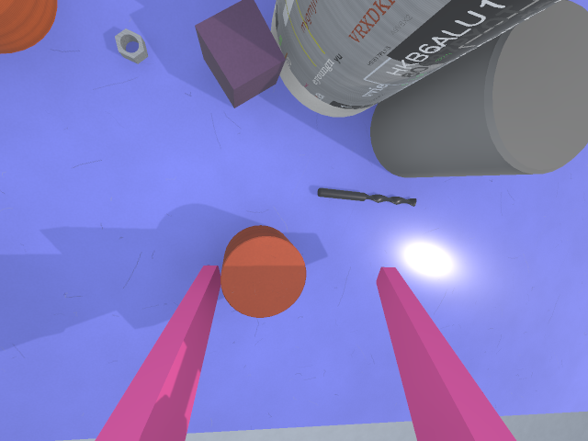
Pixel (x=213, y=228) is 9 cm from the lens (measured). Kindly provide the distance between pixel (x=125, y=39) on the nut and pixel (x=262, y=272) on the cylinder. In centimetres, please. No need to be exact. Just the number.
8
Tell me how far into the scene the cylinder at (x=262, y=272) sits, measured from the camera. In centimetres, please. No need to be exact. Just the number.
8
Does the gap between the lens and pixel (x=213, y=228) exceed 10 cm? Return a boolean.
False
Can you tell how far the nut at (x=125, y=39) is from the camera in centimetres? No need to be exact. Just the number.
7
